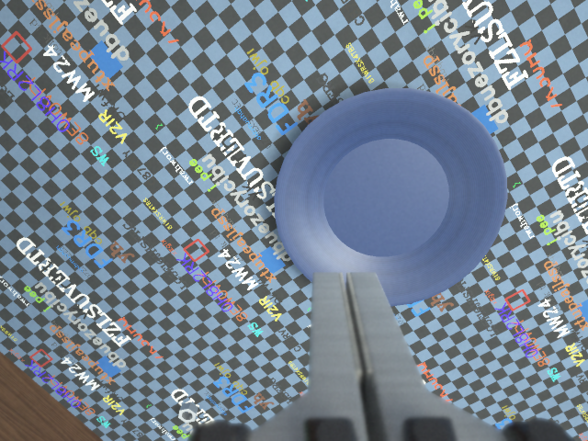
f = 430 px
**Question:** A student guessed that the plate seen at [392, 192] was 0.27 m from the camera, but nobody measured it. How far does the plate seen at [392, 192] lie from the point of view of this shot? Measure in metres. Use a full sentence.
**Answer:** The camera is separated from the plate seen at [392, 192] by 0.328 m.

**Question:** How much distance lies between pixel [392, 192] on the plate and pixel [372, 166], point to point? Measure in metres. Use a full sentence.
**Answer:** As the crow flies, pixel [392, 192] on the plate to pixel [372, 166] is 0.026 m.

